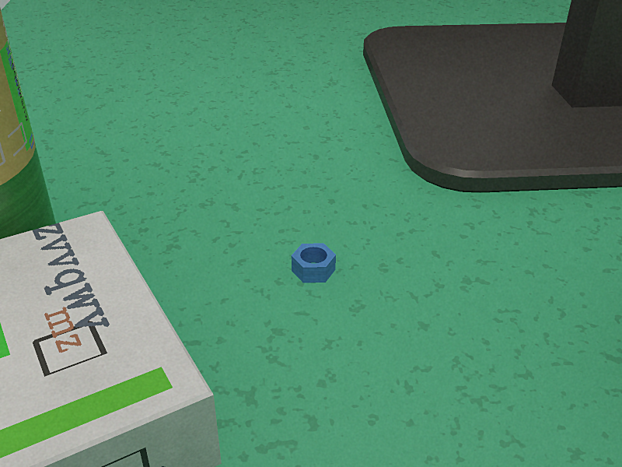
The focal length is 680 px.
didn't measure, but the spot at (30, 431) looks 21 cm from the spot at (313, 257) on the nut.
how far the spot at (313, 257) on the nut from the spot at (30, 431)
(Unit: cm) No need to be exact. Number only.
11

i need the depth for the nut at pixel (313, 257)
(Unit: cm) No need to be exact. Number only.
23

